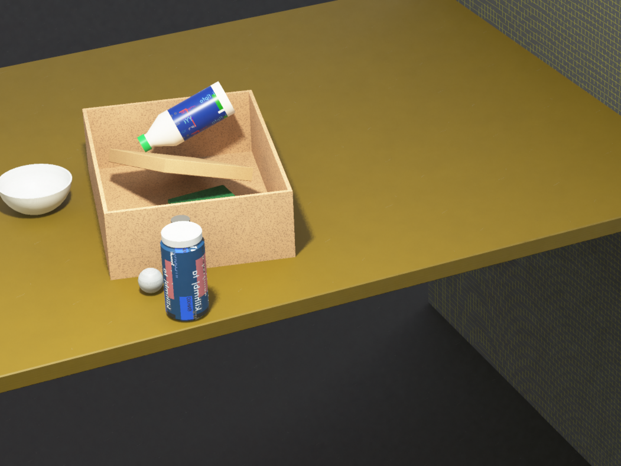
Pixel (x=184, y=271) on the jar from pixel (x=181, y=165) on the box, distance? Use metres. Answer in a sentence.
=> I'd say 0.3 m.
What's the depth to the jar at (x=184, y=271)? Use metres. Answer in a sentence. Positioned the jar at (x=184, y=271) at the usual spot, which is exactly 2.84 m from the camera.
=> No need to estimate: it's 2.84 m.
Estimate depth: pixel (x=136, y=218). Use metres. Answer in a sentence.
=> It's 2.96 m away.
